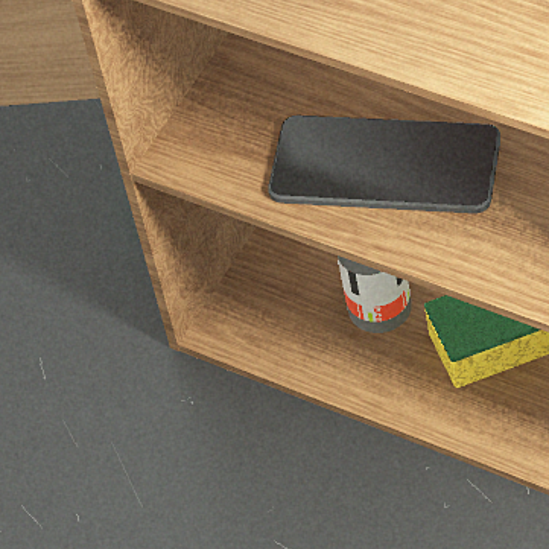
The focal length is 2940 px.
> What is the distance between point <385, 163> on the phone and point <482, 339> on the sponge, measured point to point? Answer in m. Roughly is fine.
0.2
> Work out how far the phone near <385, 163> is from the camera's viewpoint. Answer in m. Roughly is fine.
2.1
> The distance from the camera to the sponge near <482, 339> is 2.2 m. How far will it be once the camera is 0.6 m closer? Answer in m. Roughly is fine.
1.6
